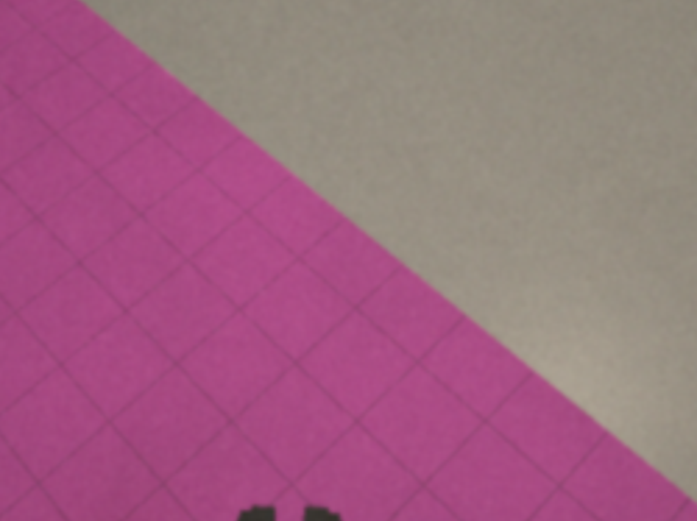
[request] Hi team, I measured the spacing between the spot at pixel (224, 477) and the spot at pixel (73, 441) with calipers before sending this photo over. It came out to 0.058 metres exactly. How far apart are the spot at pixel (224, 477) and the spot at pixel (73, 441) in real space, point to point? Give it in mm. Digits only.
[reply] 58
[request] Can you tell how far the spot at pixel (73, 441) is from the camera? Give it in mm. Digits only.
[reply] 242
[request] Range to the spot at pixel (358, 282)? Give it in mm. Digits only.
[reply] 272
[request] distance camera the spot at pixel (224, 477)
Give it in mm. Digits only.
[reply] 234
